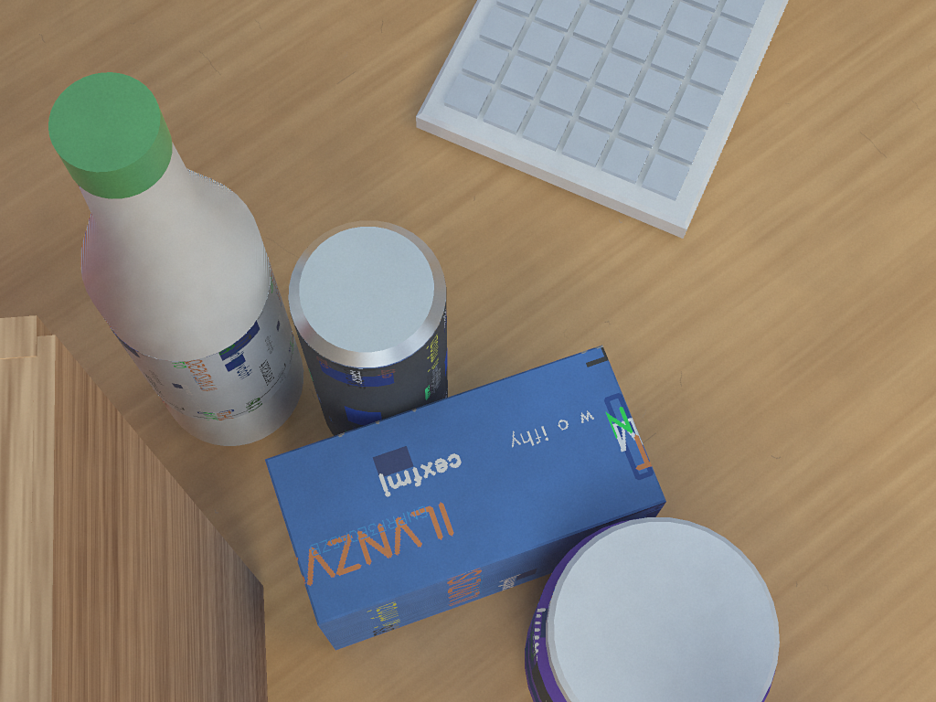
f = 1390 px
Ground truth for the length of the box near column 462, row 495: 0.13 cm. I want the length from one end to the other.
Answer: It looks closer to 0.13 m, so I'd double-check that 0.13 cm.
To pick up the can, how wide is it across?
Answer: 0.051 m
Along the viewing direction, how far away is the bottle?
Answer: 0.428 m
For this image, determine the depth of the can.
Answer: 0.46 m
